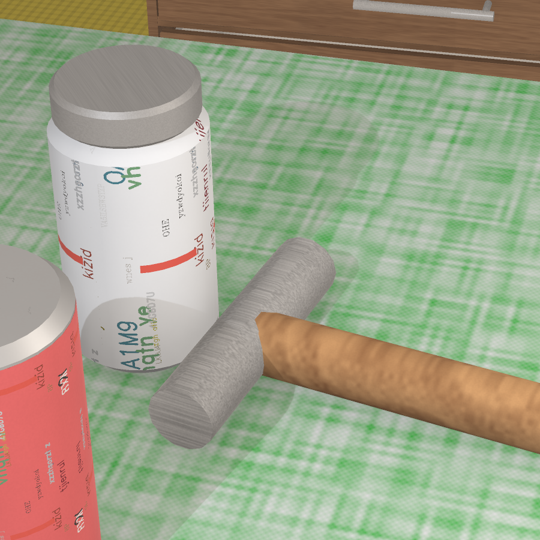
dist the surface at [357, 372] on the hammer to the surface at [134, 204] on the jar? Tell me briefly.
Looks like 104 millimeters.
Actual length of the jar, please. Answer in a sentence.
That's around 126 millimeters.
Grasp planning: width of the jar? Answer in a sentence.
That'd be about 59 millimeters.
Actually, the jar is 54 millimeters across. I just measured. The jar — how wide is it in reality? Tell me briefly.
54 millimeters wide.
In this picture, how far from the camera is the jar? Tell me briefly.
Depth: 576 millimeters.
